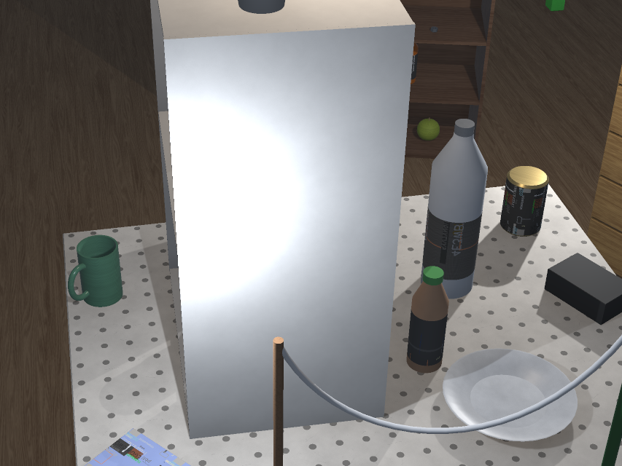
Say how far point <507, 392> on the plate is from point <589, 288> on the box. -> Roughly 0.26 metres
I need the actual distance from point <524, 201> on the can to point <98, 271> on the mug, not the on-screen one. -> Roughly 0.75 metres
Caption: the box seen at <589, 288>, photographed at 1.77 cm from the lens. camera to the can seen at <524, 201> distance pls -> Roughly 1.91 metres
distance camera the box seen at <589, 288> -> It looks closer to 1.77 metres, so I'd double-check that 1.77 cm.
